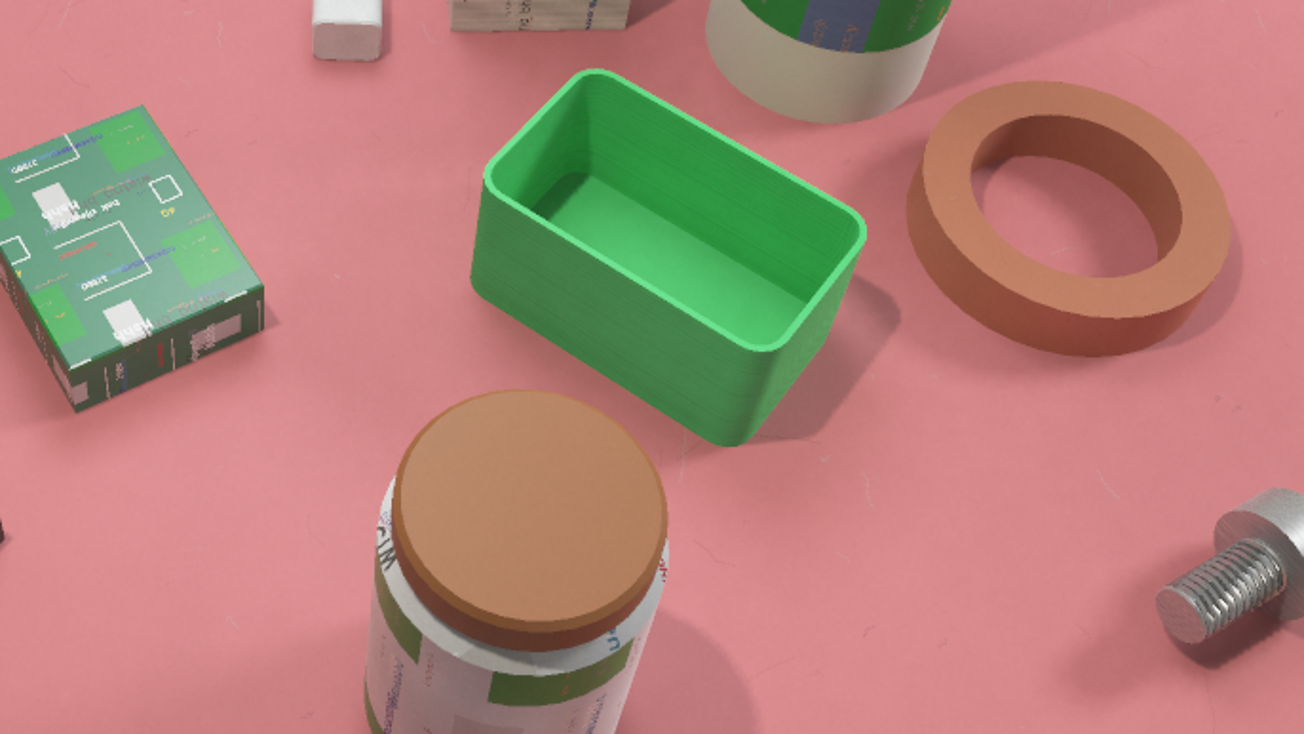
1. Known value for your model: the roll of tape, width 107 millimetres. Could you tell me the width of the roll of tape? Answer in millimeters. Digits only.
107
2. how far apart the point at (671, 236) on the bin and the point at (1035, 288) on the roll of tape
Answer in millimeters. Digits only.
127
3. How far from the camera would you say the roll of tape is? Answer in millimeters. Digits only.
664
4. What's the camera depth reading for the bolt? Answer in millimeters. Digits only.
594
